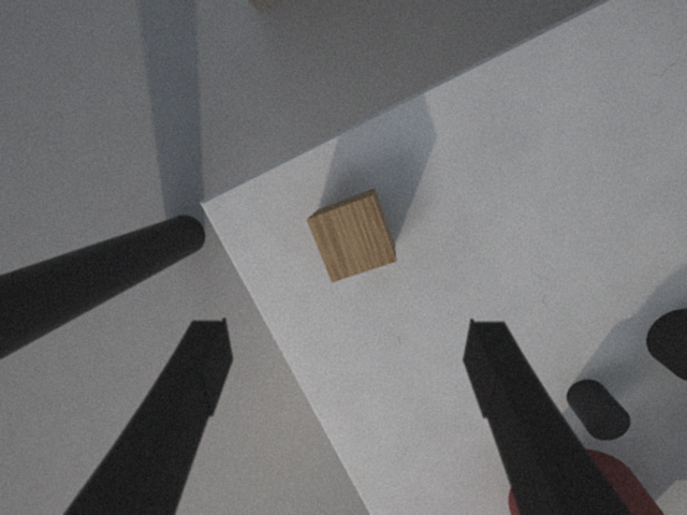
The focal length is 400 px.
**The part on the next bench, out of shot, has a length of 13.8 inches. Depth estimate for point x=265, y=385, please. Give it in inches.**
around 39 inches

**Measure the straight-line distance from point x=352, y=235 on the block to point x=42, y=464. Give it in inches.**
around 56.1 inches

